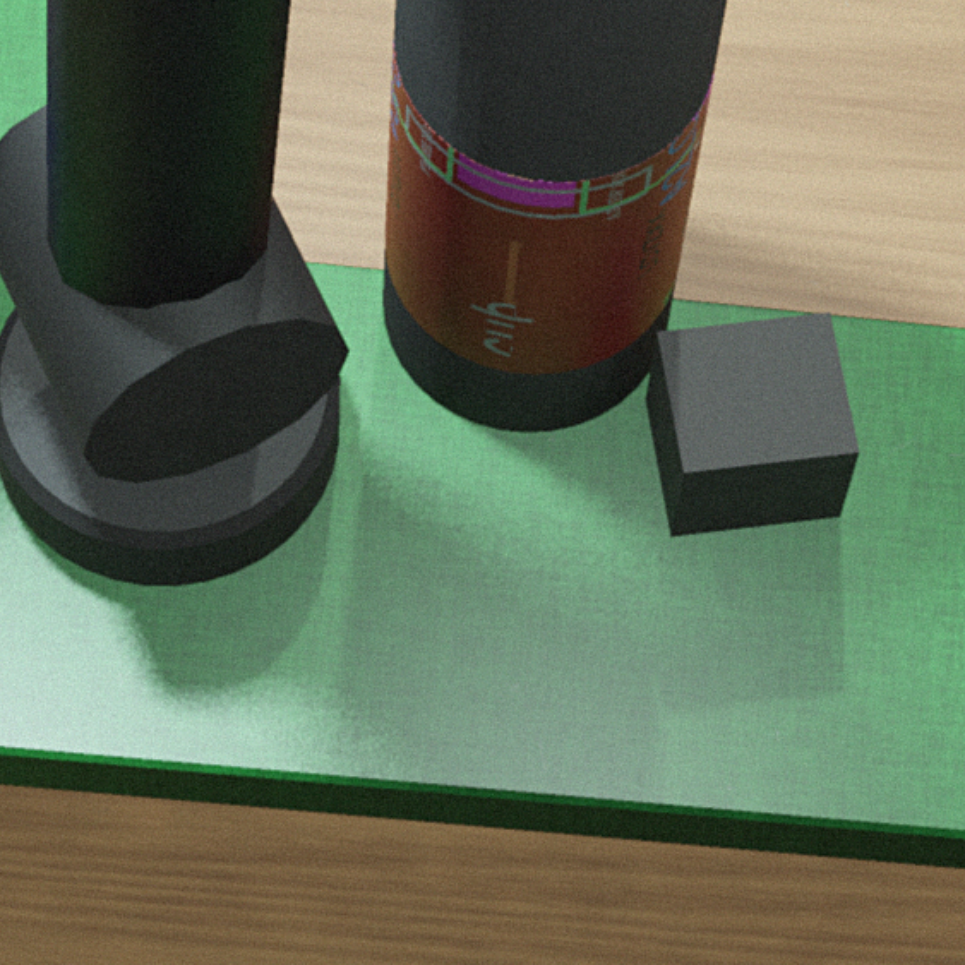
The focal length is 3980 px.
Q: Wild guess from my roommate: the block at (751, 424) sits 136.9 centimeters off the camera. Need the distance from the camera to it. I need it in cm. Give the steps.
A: True span ≈ 5.8 cm
Edge pixels: (653, 435), (850, 412)
Span in pixels = √((850 - 653)² + (435 - 412)²) = 198 px
Depth = focal length × true span / span in pixels = 3980 × 5.8 / 198 = 116.6 cm
